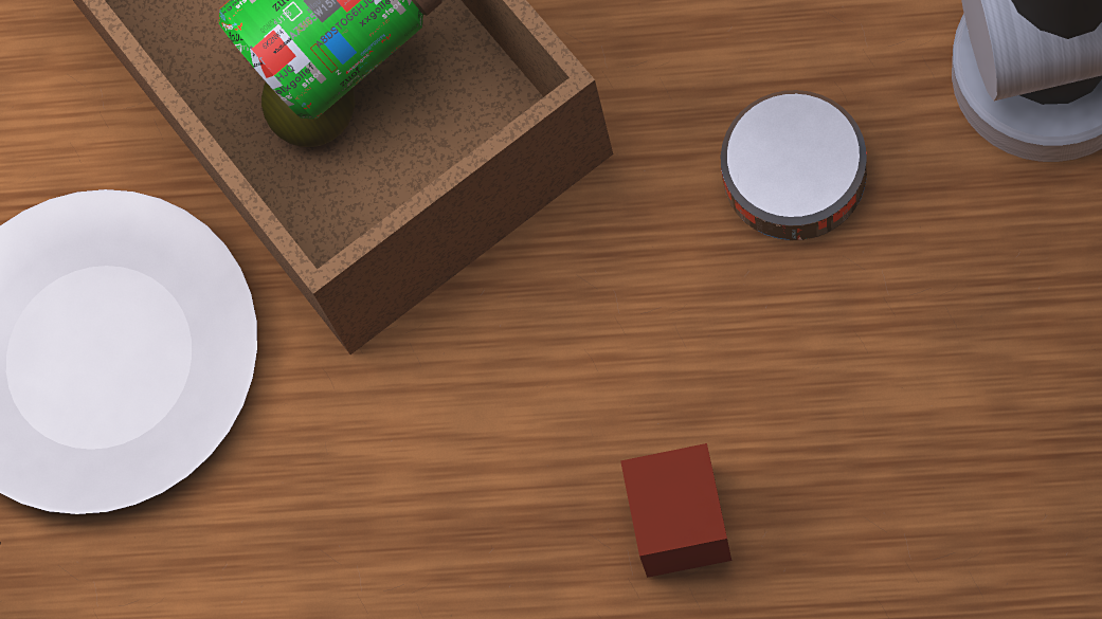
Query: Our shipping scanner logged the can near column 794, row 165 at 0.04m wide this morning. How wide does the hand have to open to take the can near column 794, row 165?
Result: The true width of the can near column 794, row 165 is 0.04m.
